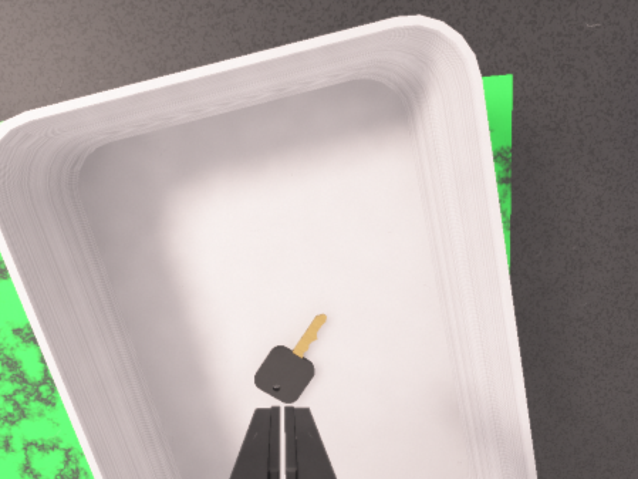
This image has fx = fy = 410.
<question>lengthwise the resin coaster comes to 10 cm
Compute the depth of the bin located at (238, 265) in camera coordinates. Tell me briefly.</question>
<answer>Close to 20.6 cm.</answer>
